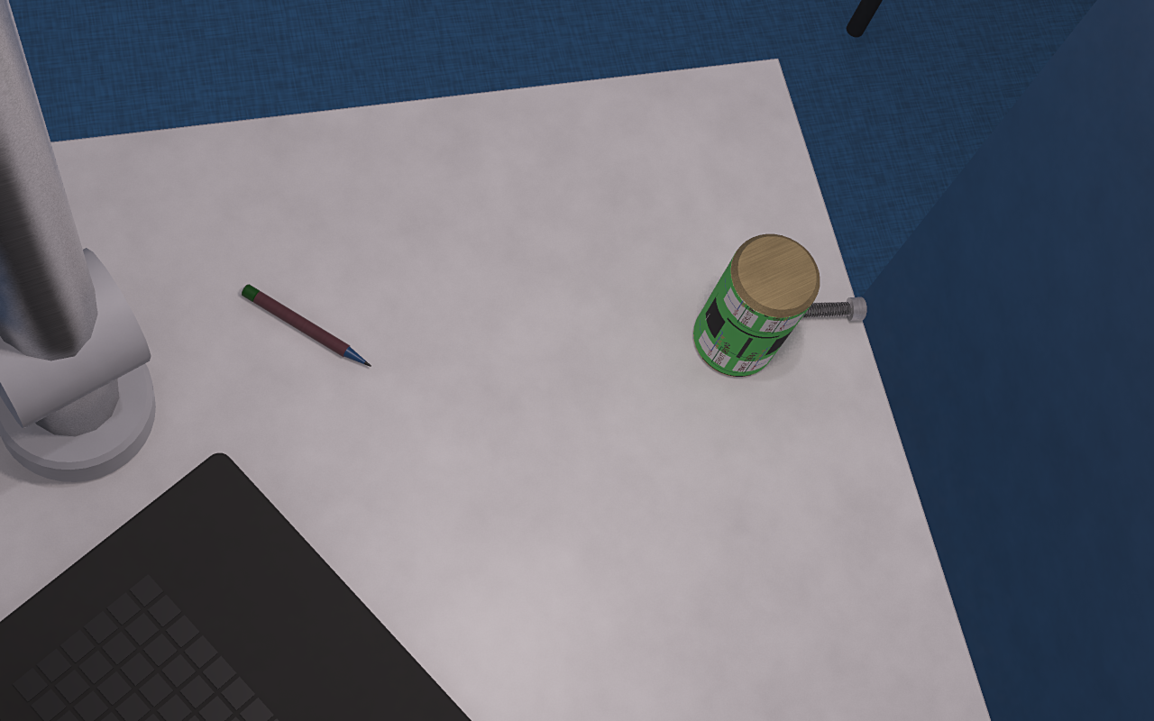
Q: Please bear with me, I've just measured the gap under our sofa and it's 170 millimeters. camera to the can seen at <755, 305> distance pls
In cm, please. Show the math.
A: Real size ≈ 6.4 cm
Edge pixels: (719, 279), (791, 331)
Size in the image = sqrt((791 - 719)^2 + (331 - 279)^2) = 89 px
Focal length ≈ 1630 px
Depth = focal length * real size / size in the image = 1630 * 6.4 / 89 = 117.2 cm
